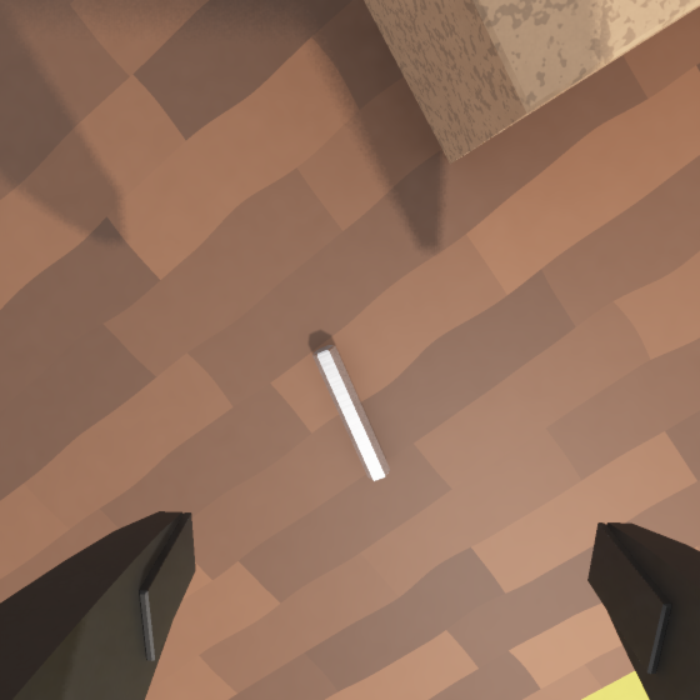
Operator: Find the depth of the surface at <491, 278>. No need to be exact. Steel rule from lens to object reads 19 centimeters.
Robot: 19 centimeters.
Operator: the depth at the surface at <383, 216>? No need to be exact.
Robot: Roughly 18 centimeters.
